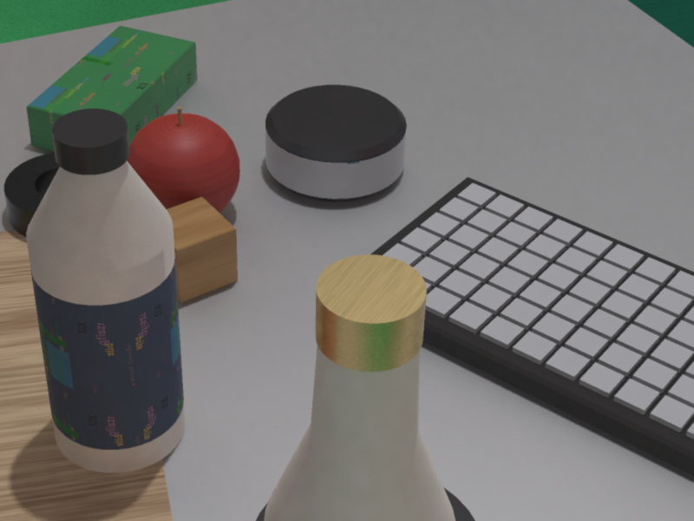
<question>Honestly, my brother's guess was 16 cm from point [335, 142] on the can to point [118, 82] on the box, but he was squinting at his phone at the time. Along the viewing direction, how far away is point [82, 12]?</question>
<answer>240.7 cm</answer>
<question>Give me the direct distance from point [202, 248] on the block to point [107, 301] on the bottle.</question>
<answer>15.3 cm</answer>
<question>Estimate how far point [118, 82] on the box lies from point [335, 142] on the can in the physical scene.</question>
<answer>15.5 cm</answer>
